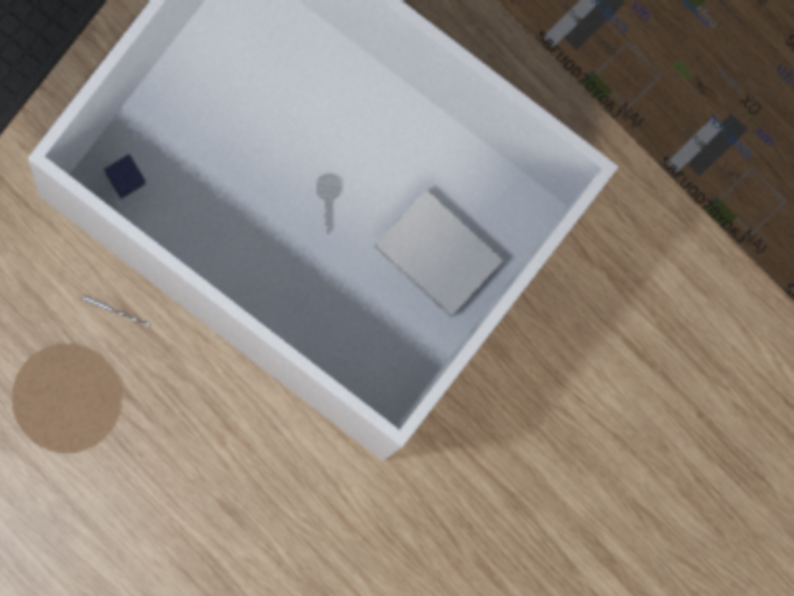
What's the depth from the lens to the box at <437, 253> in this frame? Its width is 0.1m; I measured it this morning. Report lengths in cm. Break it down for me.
Physical size = 10.0 cm (given)
Edge pixels: (399, 217), (477, 289)
Apparent size = √((477 - 399)² + (289 - 217)²) = 106 px
Focal length ≈ 2870 px
Distance from the camera = focal length × physical size / apparent size = 2870 × 10.0 / 106 = 270.8 cm
